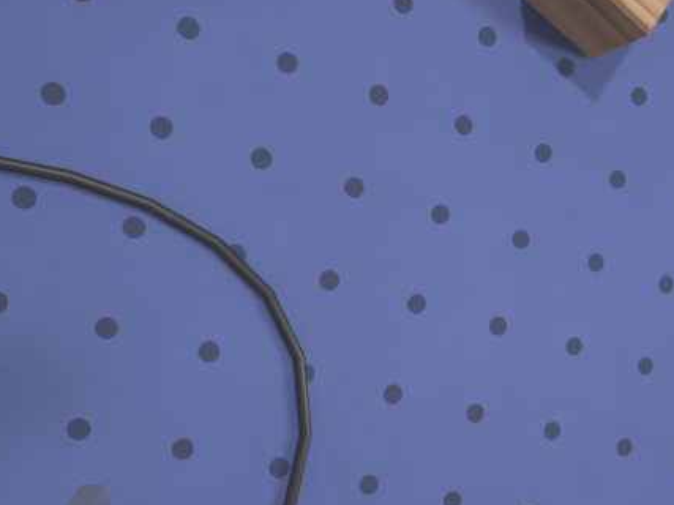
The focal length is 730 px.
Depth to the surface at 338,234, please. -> 7.5 inches
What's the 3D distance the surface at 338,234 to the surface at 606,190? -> 3.2 inches
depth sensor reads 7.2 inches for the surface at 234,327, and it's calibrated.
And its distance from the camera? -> 7.2 inches
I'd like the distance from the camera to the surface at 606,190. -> 8.2 inches
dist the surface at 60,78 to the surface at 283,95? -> 2 inches
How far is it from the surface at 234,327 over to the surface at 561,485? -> 4.1 inches
